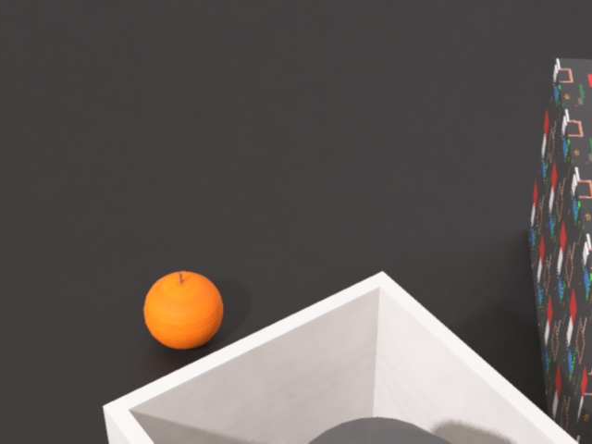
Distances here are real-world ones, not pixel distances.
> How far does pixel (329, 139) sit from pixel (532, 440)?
554 mm
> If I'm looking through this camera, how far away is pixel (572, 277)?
795 mm
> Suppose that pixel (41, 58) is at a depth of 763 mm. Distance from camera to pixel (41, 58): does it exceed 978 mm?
no
